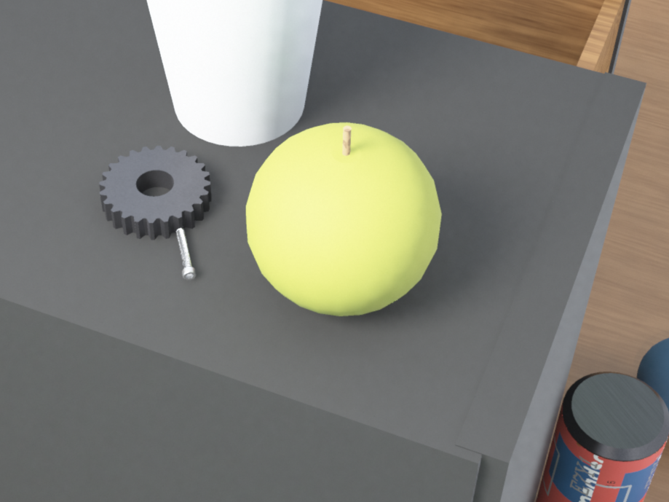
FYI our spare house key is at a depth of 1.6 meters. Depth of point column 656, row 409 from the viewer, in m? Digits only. 0.614
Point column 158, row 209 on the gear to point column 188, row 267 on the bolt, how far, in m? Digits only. 0.027
